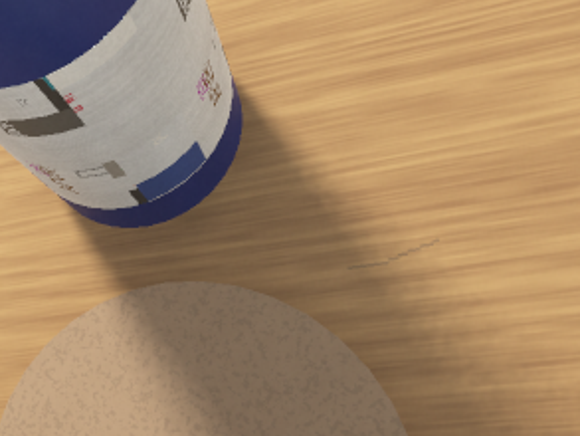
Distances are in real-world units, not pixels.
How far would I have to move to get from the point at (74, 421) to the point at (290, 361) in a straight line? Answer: 51 millimetres.
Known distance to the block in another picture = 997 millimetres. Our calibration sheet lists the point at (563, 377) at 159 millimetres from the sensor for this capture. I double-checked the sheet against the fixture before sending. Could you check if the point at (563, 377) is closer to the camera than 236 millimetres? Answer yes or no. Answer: Yes.
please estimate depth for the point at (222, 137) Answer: 168 millimetres.
